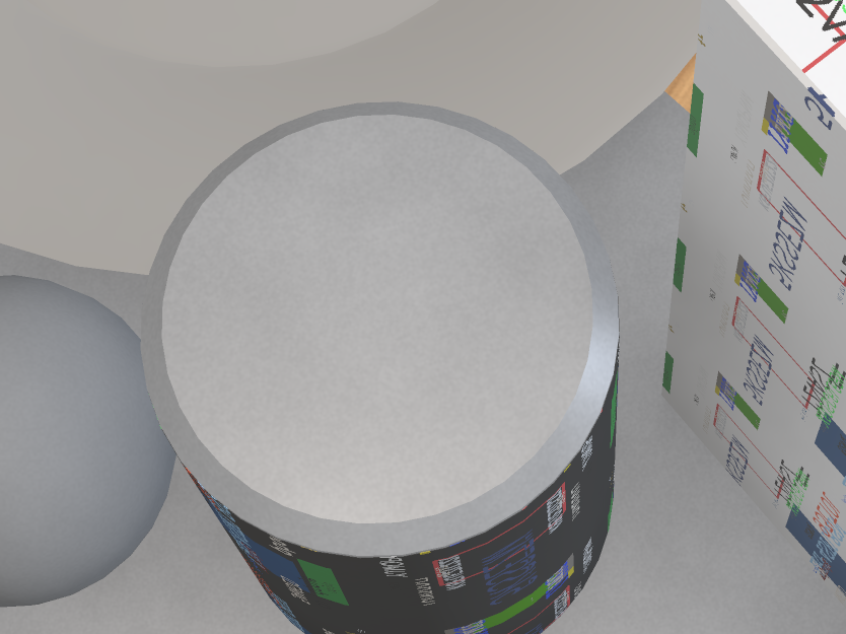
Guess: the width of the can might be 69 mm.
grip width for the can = 72 mm
